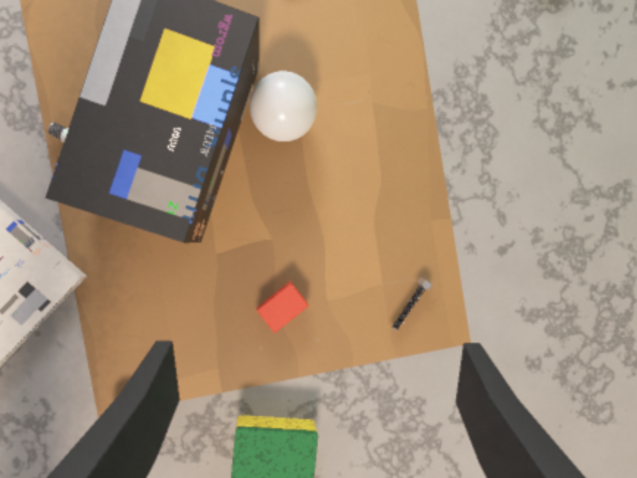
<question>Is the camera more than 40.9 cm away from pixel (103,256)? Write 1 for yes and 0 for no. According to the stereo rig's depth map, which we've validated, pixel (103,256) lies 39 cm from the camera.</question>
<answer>0.</answer>
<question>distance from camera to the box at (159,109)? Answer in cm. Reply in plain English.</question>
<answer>30.8 cm.</answer>
